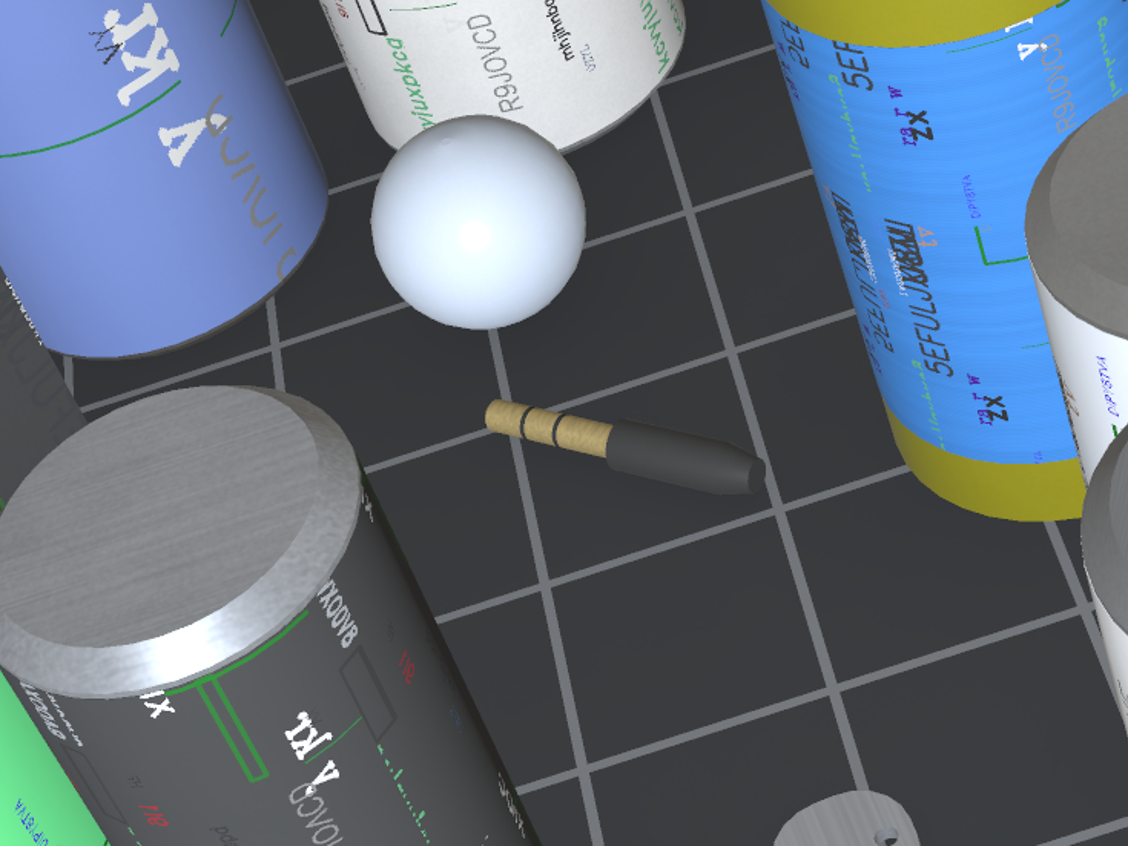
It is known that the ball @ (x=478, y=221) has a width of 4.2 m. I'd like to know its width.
About 4.2 cm, going by the photo. Is 4.2 m a typo?
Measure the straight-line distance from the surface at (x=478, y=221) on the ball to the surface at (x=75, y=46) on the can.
8.4 cm.
